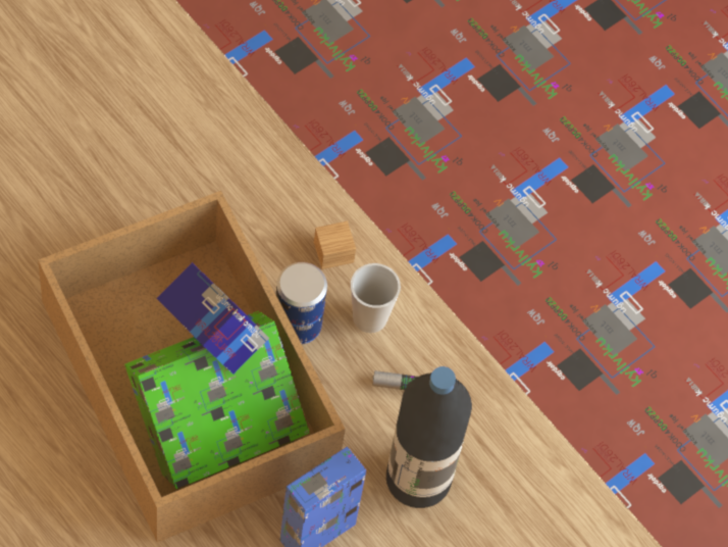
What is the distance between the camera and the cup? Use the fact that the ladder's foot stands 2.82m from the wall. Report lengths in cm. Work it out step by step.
Physical size: about 9.6 cm
Opposite edges: (375, 263), (375, 332)
Apparent size = 332 - 263 = 69 px
Focal length: about 2390 px
Depth = focal length * physical size / apparent size = 2390 * 9.6 / 69 = 332.5 cm
